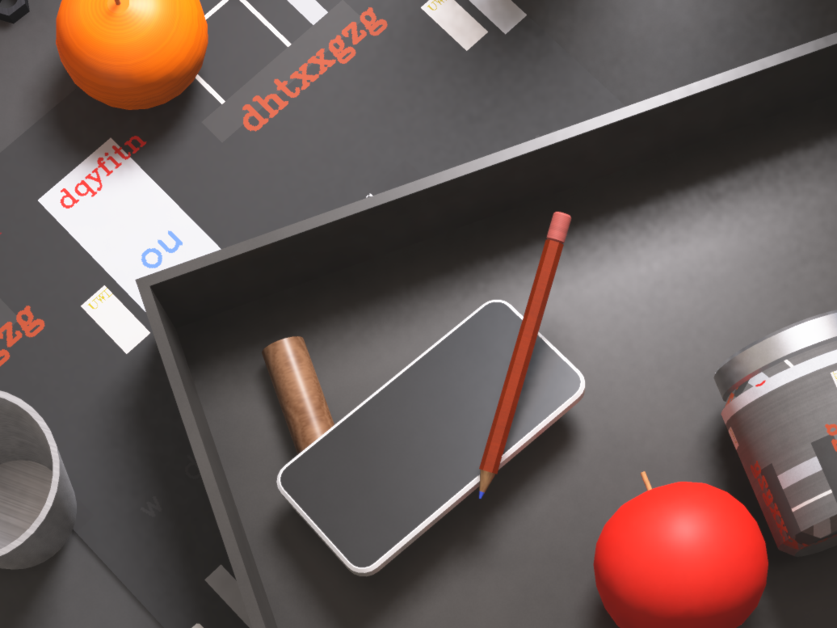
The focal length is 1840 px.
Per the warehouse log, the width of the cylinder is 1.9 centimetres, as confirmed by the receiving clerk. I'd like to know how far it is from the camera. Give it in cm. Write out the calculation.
True span ~ 1.9 cm (as stated)
Edge pixels: (279, 400), (320, 386)
Span in the image = sqrt((320 - 279)**2 + (400 - 386)**2) = 43 px
Depth = focal length * true span / span in the image = 1840 * 1.9 / 43 = 81.3 cm
